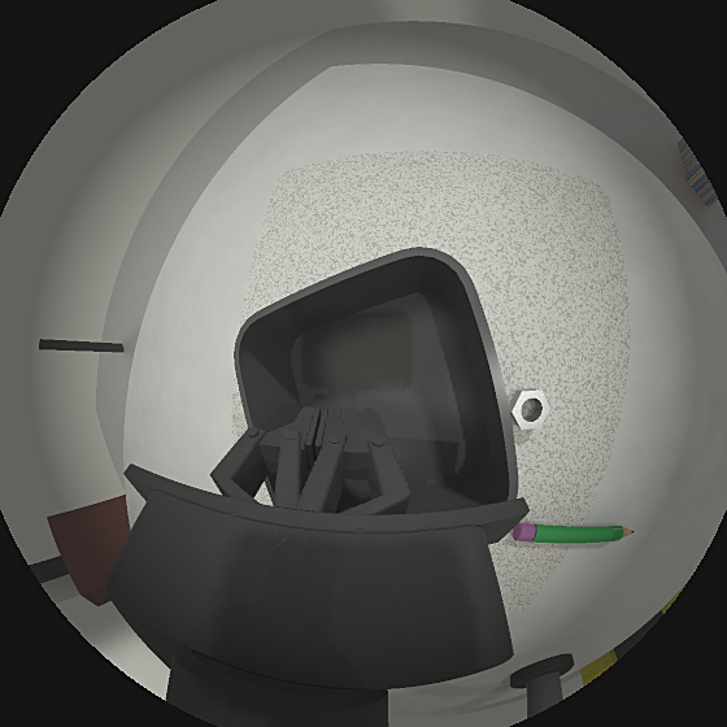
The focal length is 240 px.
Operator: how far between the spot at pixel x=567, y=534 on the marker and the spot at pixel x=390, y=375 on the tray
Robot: About 15.5 centimetres
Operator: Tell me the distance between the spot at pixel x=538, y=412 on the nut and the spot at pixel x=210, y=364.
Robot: About 23.6 centimetres
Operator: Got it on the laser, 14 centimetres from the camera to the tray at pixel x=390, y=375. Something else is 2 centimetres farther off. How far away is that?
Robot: 16 centimetres
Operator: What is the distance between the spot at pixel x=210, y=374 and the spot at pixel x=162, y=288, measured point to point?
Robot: About 17.3 centimetres
